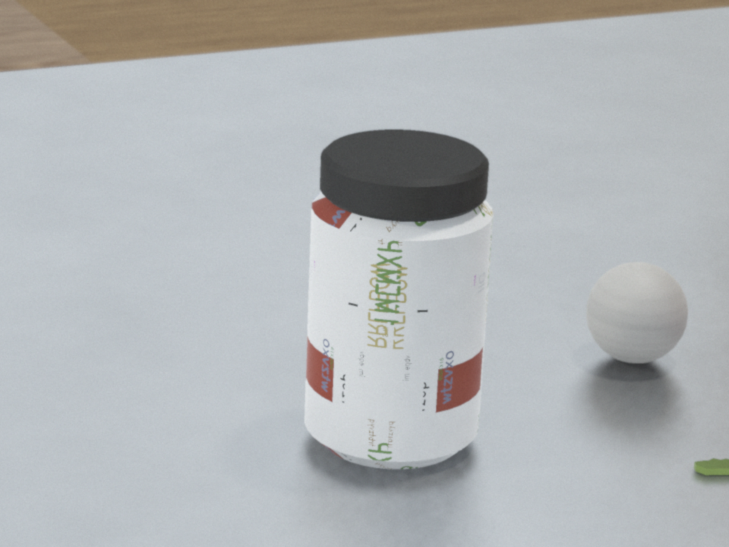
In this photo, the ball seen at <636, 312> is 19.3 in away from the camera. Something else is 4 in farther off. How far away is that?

23.3 in.

